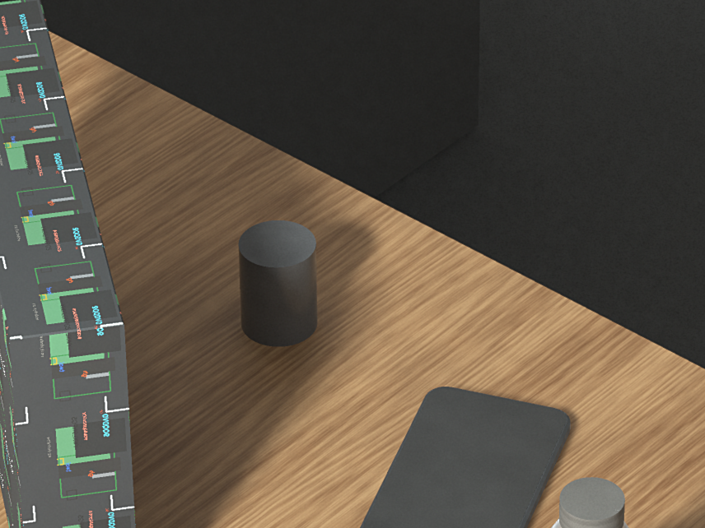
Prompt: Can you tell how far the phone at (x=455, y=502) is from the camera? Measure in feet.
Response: roughly 7 feet

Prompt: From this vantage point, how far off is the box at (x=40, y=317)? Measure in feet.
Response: roughly 6 feet

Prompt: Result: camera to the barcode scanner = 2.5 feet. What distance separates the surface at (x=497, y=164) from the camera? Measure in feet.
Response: roughly 13 feet

